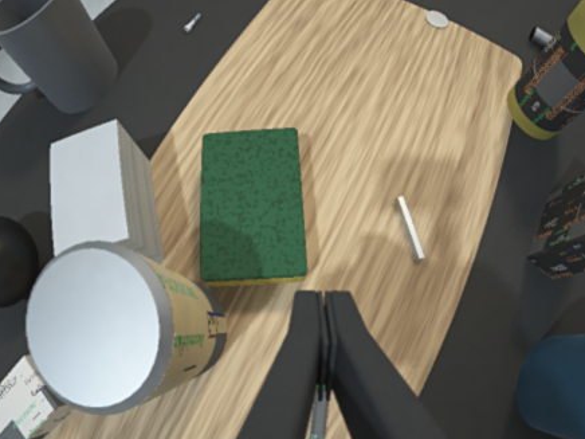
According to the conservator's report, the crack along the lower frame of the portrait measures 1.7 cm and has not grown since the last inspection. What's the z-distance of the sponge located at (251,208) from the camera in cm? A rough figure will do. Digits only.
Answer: 22
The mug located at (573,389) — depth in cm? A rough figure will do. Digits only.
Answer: 16
